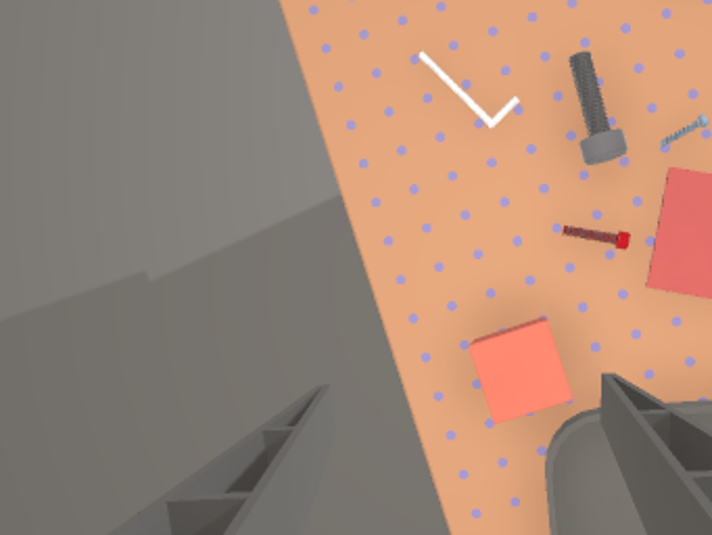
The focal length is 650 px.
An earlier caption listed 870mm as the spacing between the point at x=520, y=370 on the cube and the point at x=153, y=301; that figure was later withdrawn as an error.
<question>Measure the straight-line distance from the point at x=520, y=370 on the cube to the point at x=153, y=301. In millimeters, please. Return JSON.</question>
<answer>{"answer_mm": 1009}</answer>
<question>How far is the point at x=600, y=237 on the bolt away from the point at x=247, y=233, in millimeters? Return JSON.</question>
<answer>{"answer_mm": 896}</answer>
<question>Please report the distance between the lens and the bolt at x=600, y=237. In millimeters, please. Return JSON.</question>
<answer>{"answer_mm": 427}</answer>
